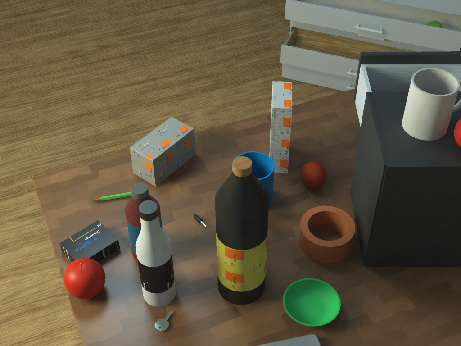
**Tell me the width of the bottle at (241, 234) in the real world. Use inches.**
3.3 inches

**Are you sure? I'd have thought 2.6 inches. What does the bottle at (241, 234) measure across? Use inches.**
3.3 inches

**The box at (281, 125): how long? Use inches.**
7.8 inches

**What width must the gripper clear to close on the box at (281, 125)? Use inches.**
1.6 inches

